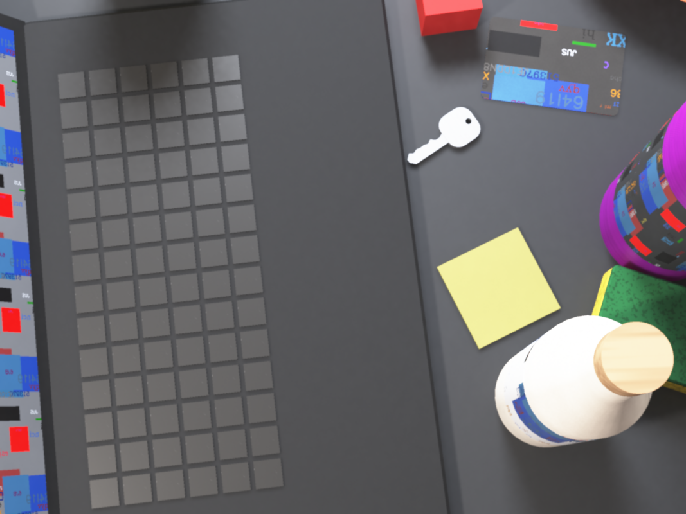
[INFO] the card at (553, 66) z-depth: 78 cm
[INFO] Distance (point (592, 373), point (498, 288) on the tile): 22 cm
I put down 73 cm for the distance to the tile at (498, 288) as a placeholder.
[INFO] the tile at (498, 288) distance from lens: 75 cm
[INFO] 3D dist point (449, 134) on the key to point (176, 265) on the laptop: 19 cm
